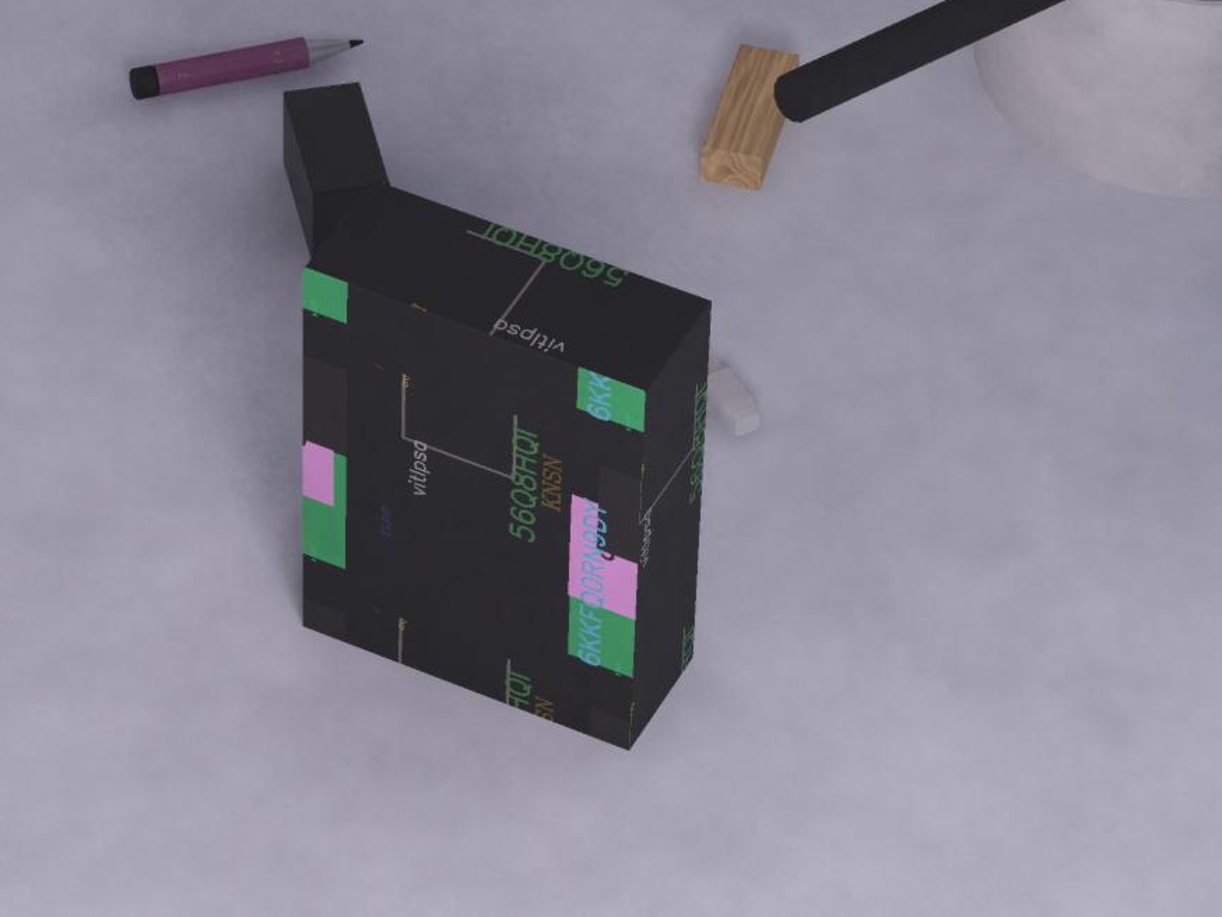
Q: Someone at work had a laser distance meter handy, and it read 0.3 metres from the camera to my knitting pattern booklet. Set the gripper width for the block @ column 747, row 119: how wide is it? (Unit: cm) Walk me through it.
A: Depth: about 329.9 cm
Edges: (718, 106), (781, 127)
Size in the image = sqrt((781 - 718)^2 + (127 - 106)^2) = 66 px
Focal length: about 7470 px
Real size = depth * size in the image / focal length = 329.9 * 66 / 7470 = 2.9 cm
